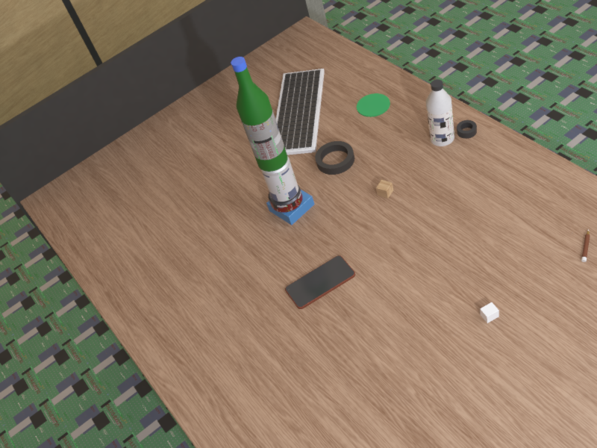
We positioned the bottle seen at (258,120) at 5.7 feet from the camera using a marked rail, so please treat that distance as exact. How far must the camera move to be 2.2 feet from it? Going by the figure you gave, it's 3.5 feet.
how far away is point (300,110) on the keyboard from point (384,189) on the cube 1.6 feet
